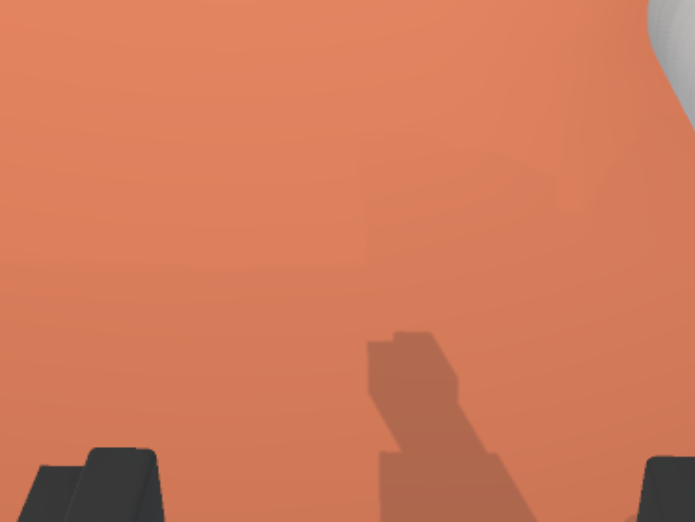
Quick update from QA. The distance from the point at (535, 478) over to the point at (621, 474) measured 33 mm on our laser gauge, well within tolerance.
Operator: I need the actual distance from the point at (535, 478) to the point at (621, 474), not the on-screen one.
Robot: A string stretched from the point at (535, 478) to the point at (621, 474) would measure 33 mm.
